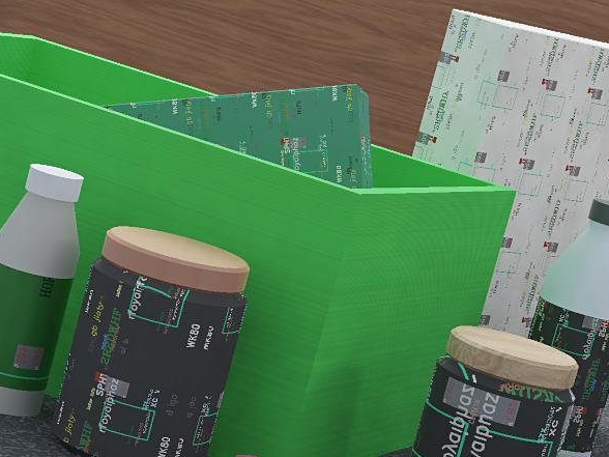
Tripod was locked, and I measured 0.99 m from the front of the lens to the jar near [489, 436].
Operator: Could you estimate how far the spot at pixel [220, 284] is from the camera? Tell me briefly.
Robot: It's 0.96 m away.
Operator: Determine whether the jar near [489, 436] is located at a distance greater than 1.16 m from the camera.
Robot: no
